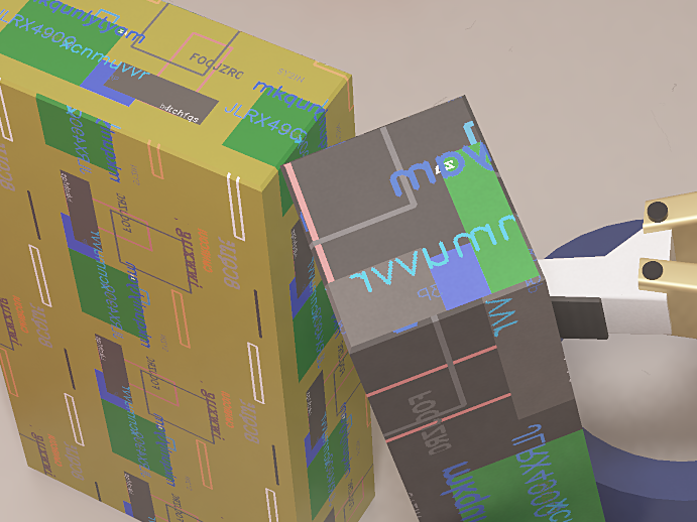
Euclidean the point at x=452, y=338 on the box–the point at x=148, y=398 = 0.205 m
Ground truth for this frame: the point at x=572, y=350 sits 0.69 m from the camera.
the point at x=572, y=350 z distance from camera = 0.69 m
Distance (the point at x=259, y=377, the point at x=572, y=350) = 0.16 m
